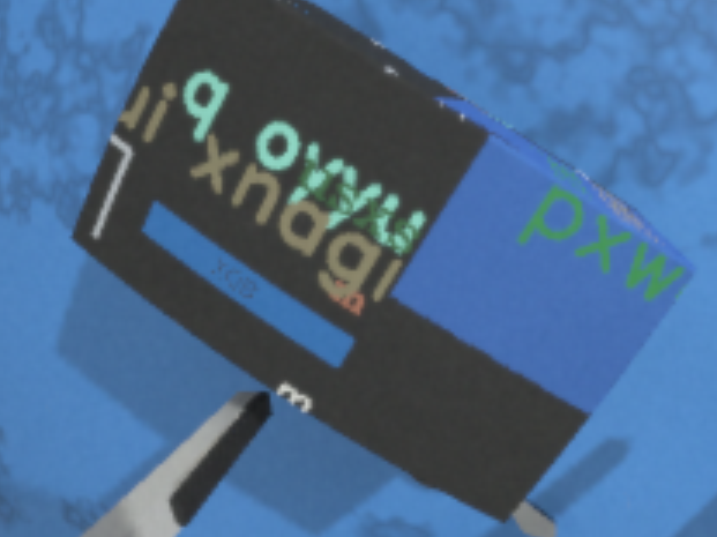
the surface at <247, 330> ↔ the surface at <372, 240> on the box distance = 3 cm
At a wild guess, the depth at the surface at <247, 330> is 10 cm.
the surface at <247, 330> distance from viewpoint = 11 cm
